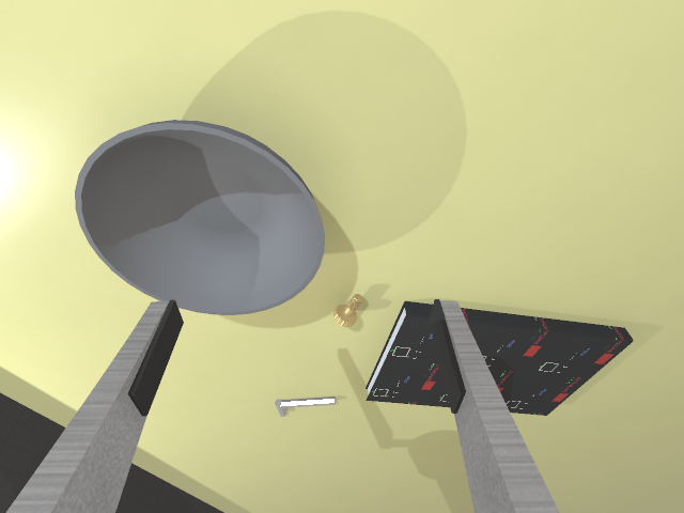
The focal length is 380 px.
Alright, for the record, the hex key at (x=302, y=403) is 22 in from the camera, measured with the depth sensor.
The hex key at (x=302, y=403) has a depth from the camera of 22 in.
